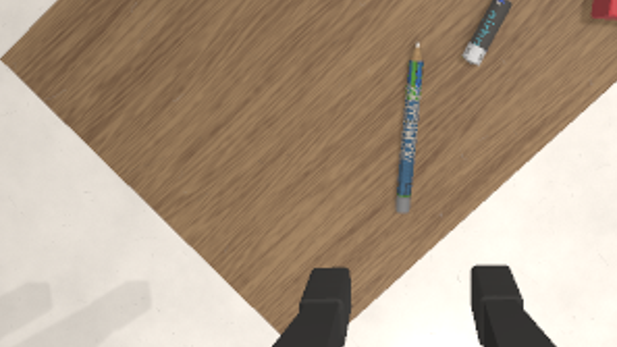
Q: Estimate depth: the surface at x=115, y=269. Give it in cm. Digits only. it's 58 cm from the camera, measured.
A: 58
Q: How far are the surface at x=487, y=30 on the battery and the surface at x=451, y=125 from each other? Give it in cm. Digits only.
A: 9.1
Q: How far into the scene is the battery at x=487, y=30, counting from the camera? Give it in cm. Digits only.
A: 45.7
